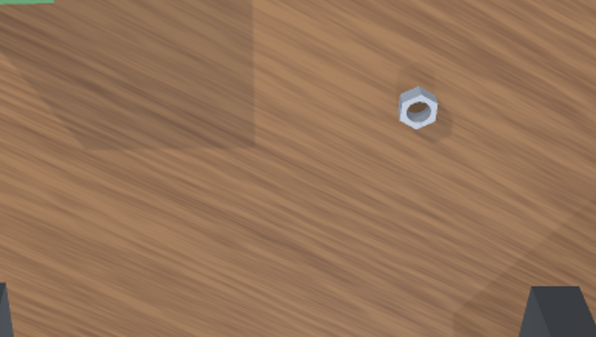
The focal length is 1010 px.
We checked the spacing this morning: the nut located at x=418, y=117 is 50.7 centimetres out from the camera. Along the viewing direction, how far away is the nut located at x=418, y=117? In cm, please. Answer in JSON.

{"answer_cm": 50.7}

